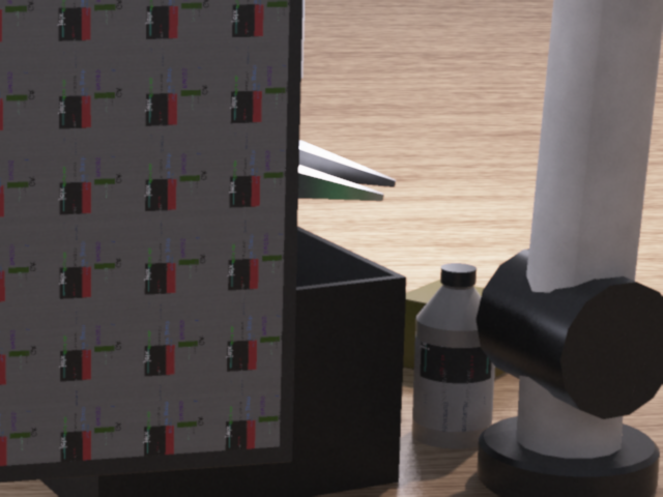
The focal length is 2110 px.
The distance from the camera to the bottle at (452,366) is 1.75 metres.
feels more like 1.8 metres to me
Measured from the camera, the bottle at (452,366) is 1.75 metres away.
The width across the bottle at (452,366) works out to 0.06 metres.
